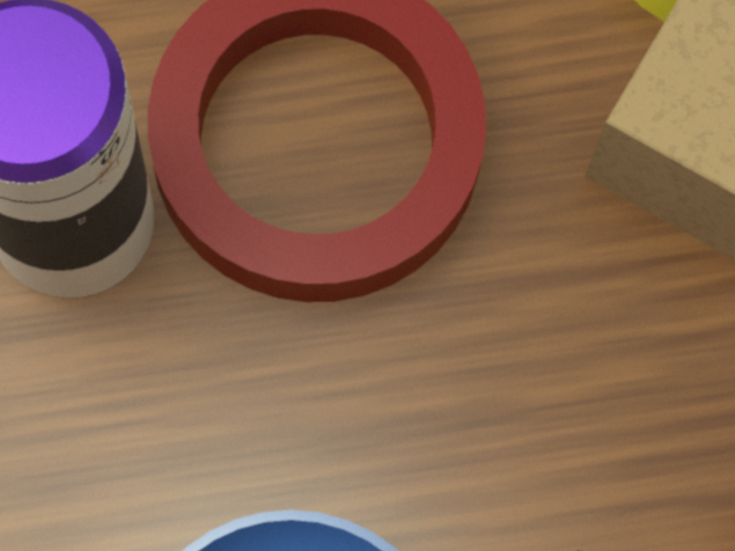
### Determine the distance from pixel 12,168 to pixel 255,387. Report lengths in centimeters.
15

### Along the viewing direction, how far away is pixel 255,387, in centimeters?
74.3

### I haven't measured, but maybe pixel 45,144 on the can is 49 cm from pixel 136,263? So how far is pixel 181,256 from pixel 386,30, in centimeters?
9.9

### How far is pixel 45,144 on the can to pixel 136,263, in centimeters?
12.7

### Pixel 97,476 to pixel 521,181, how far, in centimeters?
16.8

